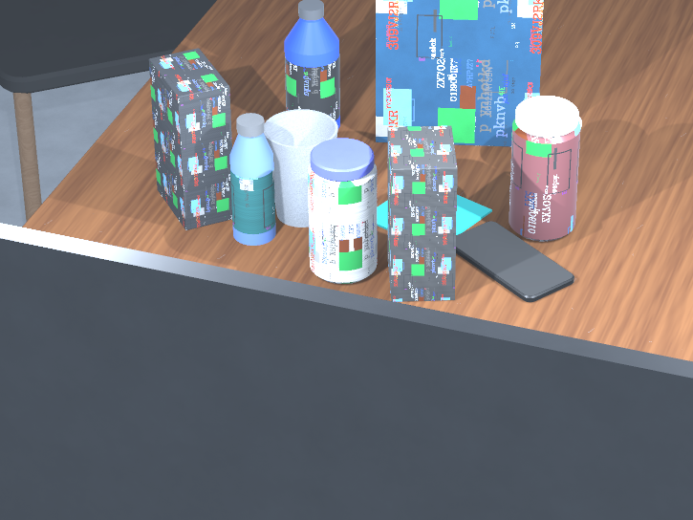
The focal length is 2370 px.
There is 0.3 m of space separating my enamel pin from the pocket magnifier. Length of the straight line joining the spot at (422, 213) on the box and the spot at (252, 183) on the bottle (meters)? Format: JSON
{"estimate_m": 0.2}

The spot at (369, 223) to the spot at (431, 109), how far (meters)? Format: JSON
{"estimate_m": 0.3}

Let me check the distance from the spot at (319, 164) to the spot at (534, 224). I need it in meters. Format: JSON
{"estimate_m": 0.3}

